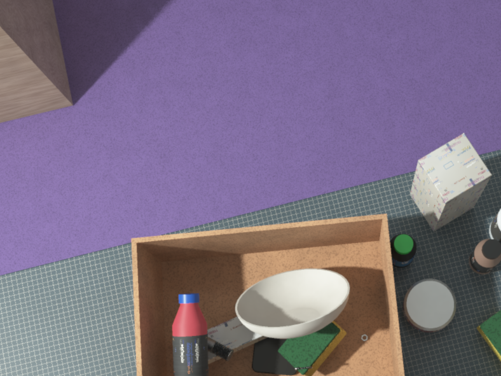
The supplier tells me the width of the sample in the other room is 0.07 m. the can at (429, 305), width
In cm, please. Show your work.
Depth ~ 138.2 cm
Endpoints: (406, 293), (453, 317)
Span in the image = sqrt((453 - 406)**2 + (317 - 293)**2) = 53 px
Focal length ~ 860 px
Real span = depth * span in the image / focal length = 138.2 * 53 / 860 = 8.5 cm
